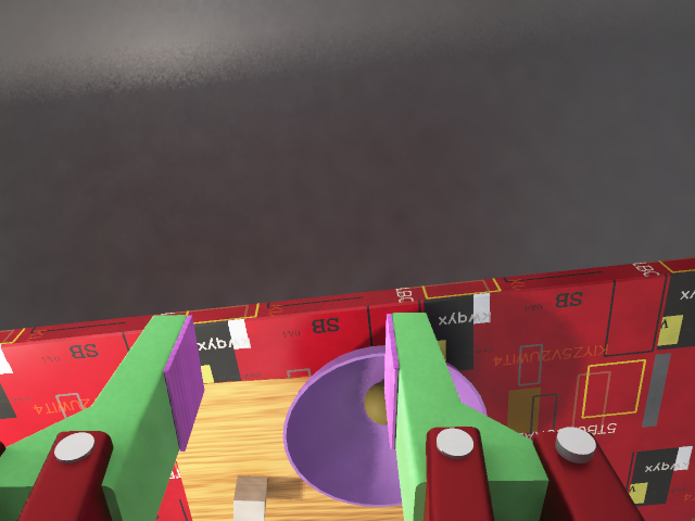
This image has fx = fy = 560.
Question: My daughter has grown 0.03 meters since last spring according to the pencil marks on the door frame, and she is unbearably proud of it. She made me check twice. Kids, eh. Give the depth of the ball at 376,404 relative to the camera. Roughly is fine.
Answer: 0.5 meters.

